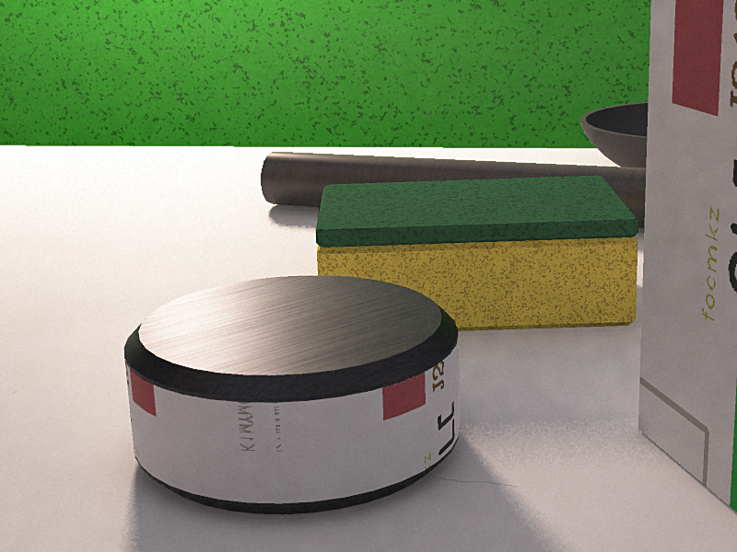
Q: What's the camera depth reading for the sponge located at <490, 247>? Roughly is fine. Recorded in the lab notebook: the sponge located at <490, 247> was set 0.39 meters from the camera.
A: 0.39 meters.
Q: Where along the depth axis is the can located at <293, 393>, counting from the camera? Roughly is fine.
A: Approximately 0.27 meters.
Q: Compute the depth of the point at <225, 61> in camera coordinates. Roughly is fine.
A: Approximately 0.98 meters.
